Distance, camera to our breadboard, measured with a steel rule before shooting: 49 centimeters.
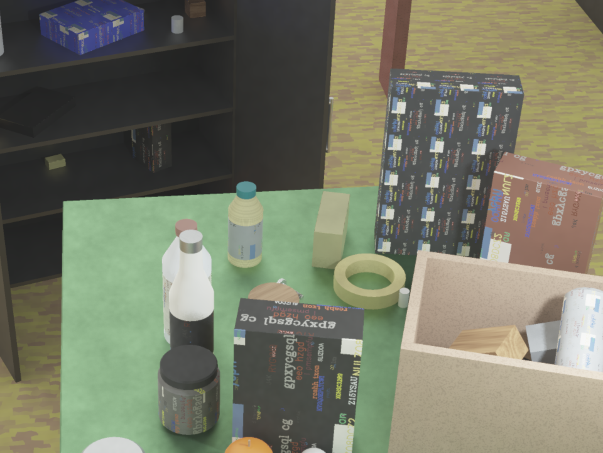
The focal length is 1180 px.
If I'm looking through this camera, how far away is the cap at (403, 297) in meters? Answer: 1.78
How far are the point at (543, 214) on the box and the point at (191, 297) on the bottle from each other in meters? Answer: 0.52
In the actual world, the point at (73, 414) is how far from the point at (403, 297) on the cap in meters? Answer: 0.52
